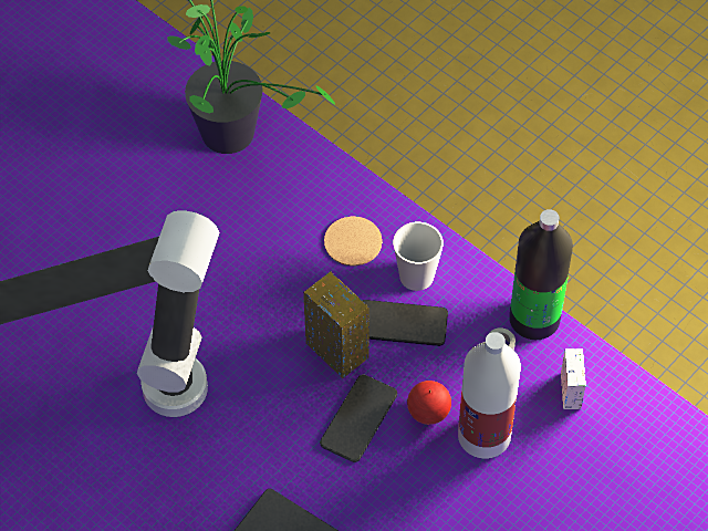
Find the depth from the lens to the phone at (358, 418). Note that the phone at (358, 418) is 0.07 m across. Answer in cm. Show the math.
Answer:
Actual span ≈ 7.0 cm (as stated)
Edge pixels: (340, 407), (377, 429)
Apparent span = √((377 - 340)² + (429 - 407)²) = 43 px
Focal length ≈ 1920 px
Depth = focal length · actual span / apparent span = 1920 · 7.0 / 43 = 312.6 cm
